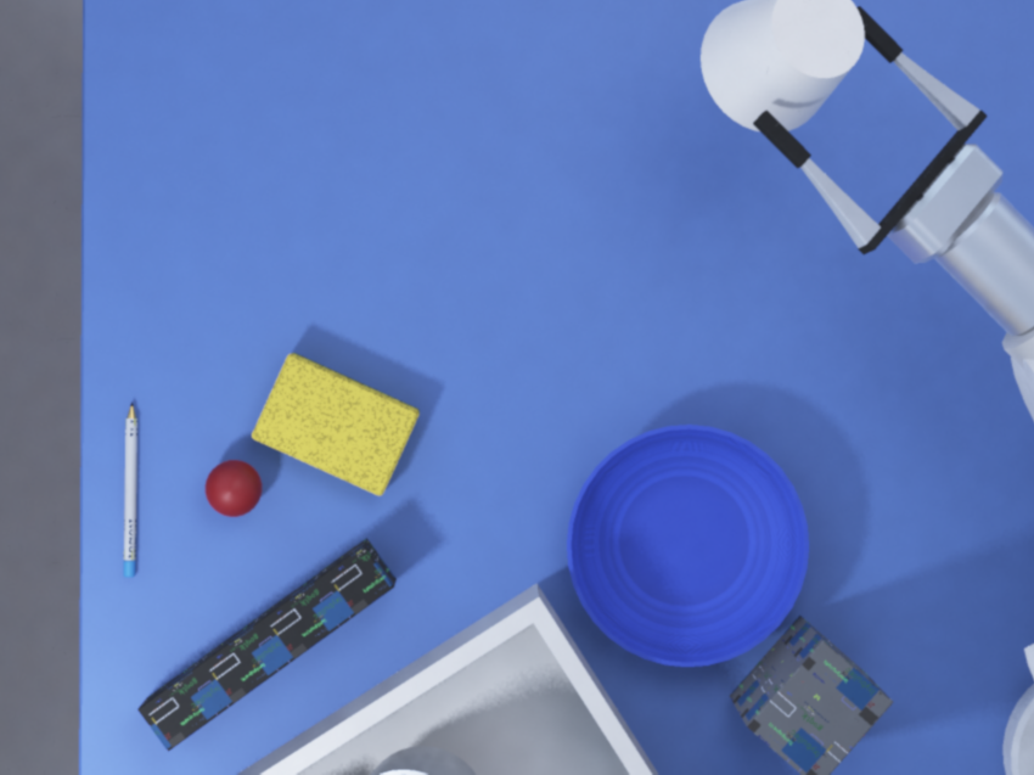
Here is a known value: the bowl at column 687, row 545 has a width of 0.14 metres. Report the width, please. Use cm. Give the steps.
True span = 14.0 cm (your figure)
Answer: 14.0 cm
